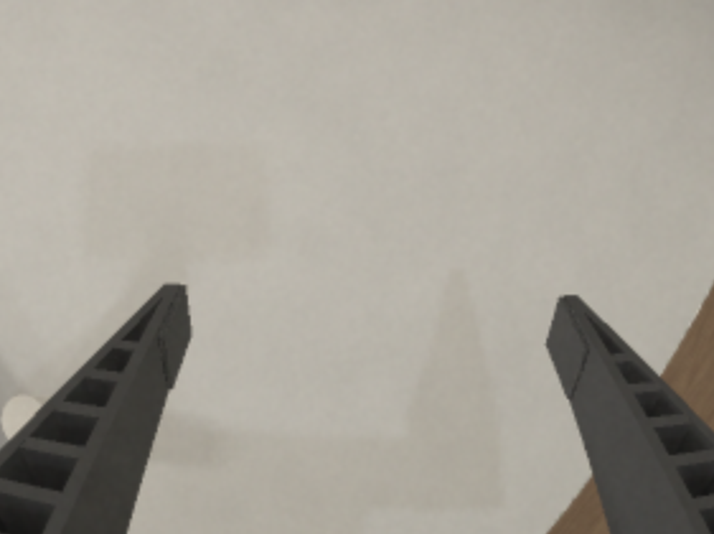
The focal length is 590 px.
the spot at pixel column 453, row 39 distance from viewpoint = 25.2 cm
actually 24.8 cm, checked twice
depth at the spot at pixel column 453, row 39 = 24.8 cm
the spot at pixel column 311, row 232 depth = 22.7 cm
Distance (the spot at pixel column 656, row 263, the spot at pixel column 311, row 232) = 14.9 cm
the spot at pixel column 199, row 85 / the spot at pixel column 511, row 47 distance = 14.2 cm
